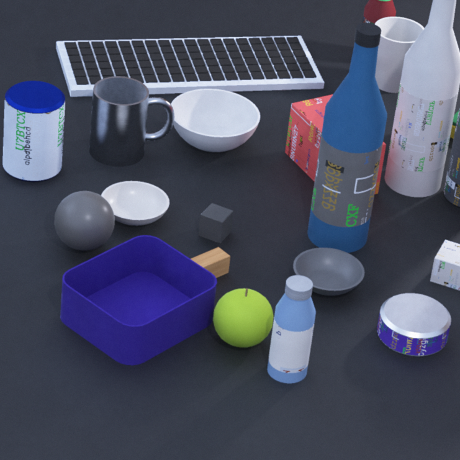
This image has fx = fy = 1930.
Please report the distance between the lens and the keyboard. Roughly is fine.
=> 272 cm
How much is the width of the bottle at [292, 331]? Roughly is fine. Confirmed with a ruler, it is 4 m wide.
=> It looks closer to 4 cm, so I'd double-check that 4 m.
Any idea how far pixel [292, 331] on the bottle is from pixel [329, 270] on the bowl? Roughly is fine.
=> 24 cm
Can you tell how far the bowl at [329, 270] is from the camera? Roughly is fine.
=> 238 cm
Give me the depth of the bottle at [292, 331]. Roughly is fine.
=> 216 cm
